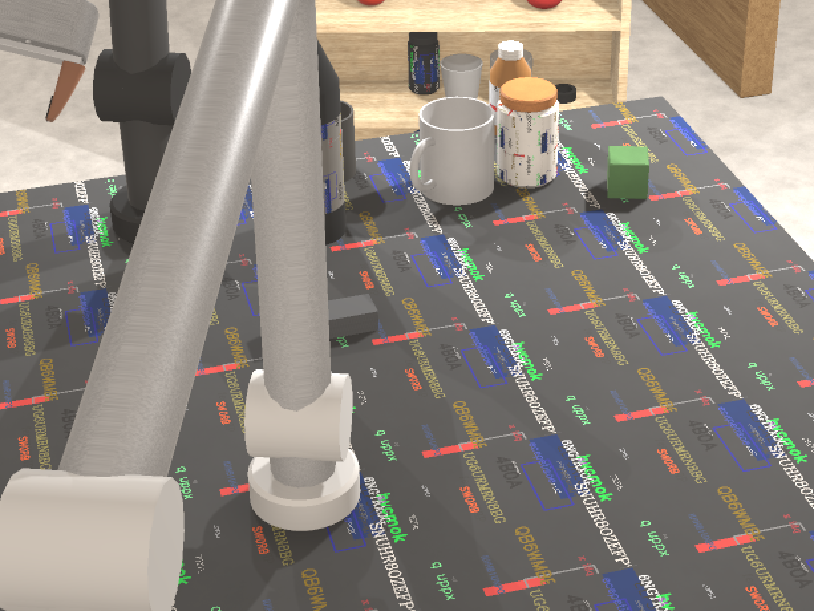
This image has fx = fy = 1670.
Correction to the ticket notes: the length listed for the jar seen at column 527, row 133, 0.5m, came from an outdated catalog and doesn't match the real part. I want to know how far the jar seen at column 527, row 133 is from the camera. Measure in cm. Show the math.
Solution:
Real span ≈ 12.8 cm
Edges: (526, 188), (529, 77)
Apparent span = √((529 − 526)² + (188 − 77)²) = 111 px
Depth = focal length × real span ÷ apparent span = 1670 × 12.8 ÷ 111 = 192.6 cm
